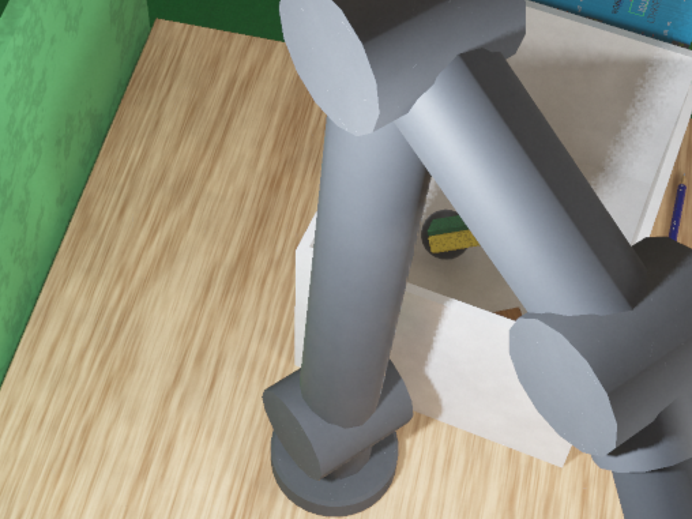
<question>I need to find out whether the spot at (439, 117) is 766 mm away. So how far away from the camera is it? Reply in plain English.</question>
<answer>The camera is 742 mm from the spot at (439, 117).</answer>
